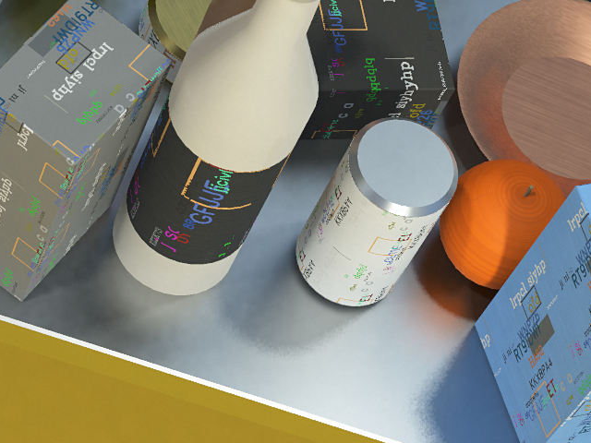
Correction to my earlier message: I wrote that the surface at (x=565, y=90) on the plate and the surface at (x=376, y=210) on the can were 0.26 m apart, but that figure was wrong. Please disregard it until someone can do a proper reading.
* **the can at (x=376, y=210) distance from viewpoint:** 1.47 m
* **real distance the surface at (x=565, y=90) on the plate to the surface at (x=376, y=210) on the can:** 0.27 m
